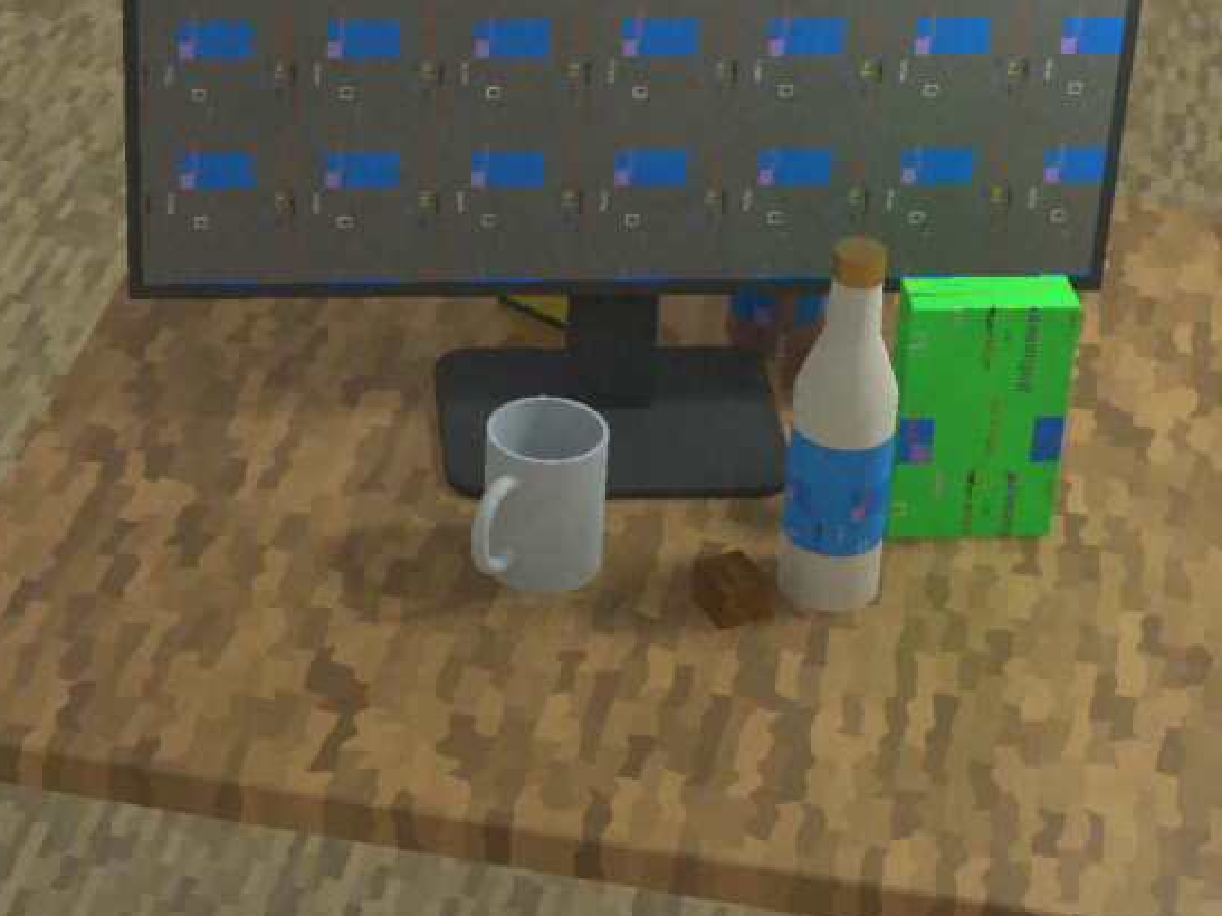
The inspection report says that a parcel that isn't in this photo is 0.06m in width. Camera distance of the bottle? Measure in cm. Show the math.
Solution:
Real size ≈ 5.9 cm
Opposite edges: (791, 419), (893, 429)
Size in the image = √((893 − 791)² + (429 − 419)²) = 102 px
Focal length ≈ 3310 px
Distance = focal length × real size ÷ size in the image = 3310 × 5.9 ÷ 102 = 191.5 cm
